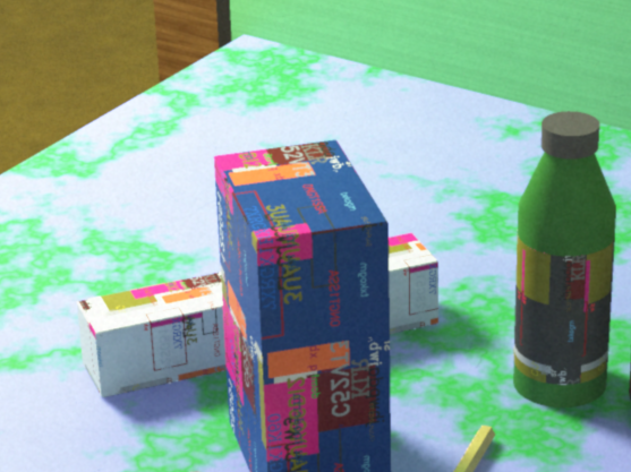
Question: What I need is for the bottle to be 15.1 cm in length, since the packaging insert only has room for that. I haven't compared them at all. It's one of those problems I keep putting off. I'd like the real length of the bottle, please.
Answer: ~16.4 cm.

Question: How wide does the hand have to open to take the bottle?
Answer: ~5.1 cm.

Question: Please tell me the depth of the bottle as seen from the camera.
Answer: ~108 cm.

